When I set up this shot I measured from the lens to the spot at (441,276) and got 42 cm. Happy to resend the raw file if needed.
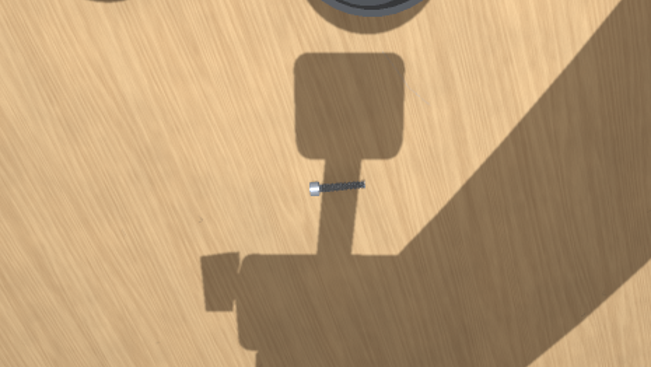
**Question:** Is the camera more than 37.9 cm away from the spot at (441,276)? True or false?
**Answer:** true

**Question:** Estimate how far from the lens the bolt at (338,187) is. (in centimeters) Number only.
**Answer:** 39

